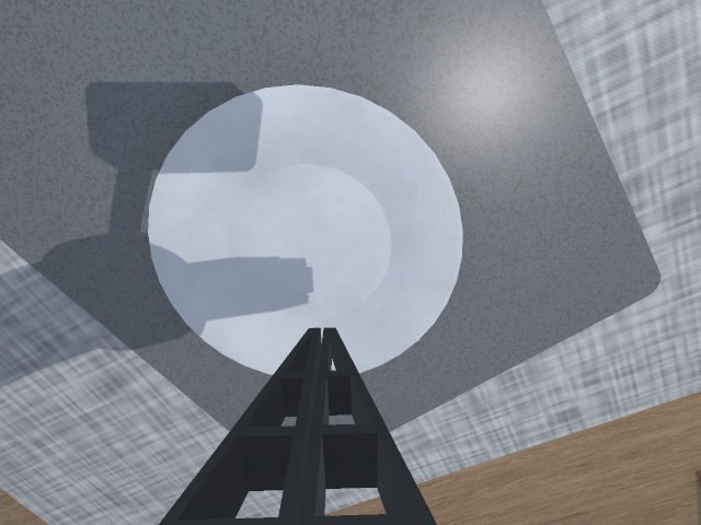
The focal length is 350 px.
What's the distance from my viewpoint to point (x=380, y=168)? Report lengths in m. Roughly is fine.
0.18 meters

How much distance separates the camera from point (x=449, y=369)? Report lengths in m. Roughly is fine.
0.25 meters

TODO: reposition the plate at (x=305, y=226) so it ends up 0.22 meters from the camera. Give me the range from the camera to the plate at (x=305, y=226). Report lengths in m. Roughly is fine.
0.2 meters

